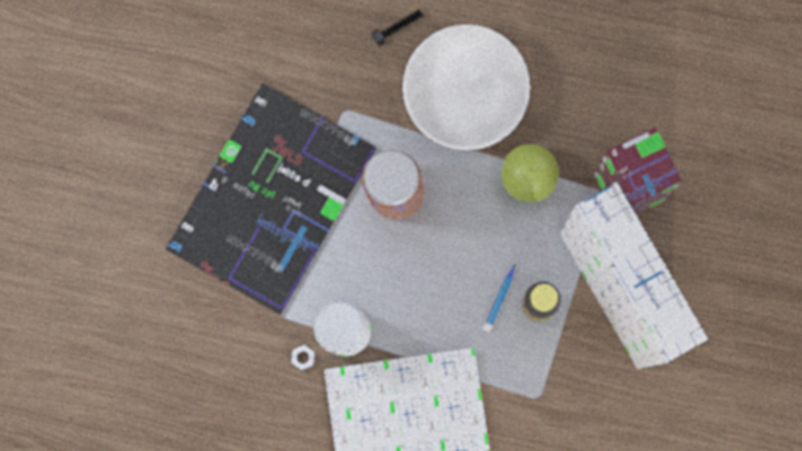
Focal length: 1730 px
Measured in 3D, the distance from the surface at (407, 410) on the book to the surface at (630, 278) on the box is 0.41 metres.
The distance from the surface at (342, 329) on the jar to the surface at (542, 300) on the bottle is 0.24 metres.
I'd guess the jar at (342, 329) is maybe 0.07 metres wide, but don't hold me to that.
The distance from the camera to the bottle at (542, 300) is 2.01 metres.
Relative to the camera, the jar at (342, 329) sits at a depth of 2.03 metres.
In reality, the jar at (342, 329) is 0.06 metres wide.
